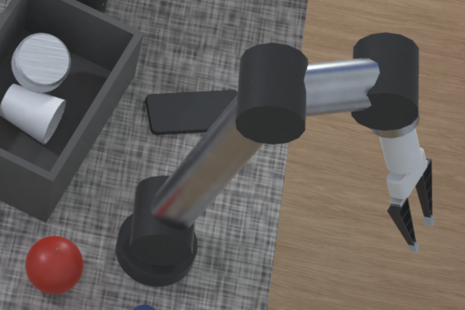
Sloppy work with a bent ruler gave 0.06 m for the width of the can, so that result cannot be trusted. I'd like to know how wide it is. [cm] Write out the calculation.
Distance ≈ 284.2 cm
Edges: (18, 45), (63, 79)
Span in pixels = √((63 - 18)² + (79 - 45)²) = 56 px
Focal length ≈ 1910 px
Actual span = distance × span in pixels / focal length = 284.2 × 56 / 1910 = 8.3 cm
